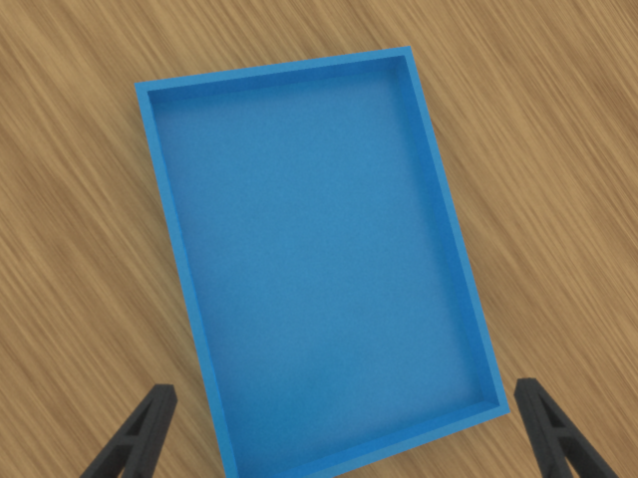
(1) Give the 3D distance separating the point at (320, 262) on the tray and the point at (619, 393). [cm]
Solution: Between the point at (320, 262) on the tray and the point at (619, 393), the distance is 17.4 cm.
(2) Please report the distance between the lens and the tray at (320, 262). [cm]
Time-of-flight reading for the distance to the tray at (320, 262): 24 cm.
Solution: The distance between the lens and the tray at (320, 262) is 24 cm.
